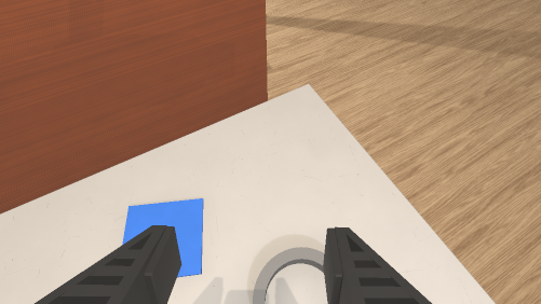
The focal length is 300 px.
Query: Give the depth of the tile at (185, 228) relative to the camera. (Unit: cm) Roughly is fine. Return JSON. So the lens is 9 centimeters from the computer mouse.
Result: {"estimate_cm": 37}
